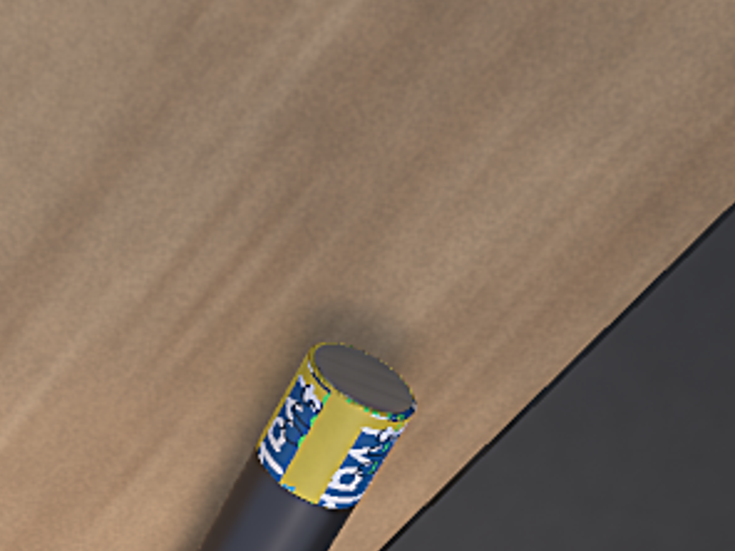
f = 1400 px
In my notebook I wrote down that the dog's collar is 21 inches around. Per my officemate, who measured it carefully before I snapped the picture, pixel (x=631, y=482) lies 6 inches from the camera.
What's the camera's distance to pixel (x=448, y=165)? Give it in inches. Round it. 5 inches.
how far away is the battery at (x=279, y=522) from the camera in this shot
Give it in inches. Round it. 5 inches.
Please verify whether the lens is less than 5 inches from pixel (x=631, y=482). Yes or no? No.
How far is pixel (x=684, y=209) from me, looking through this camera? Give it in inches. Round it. 5 inches.
